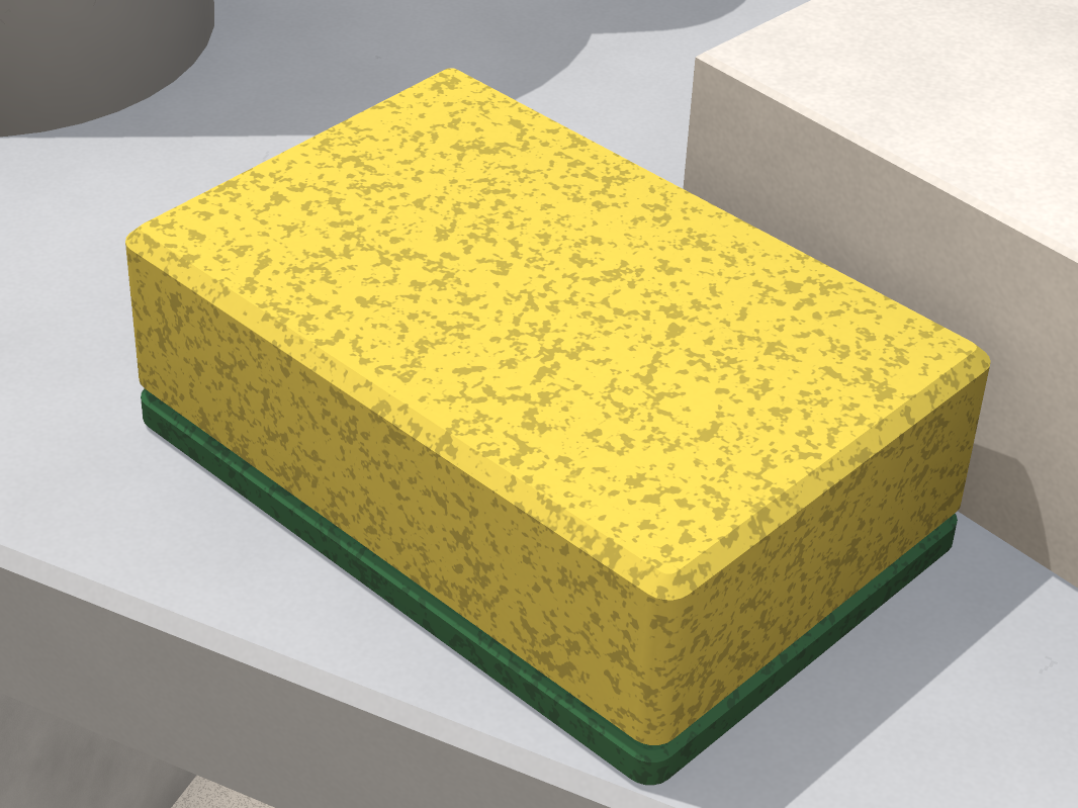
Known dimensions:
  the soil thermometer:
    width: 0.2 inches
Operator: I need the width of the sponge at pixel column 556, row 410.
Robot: 2.7 inches
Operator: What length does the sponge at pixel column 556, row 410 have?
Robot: 4 inches
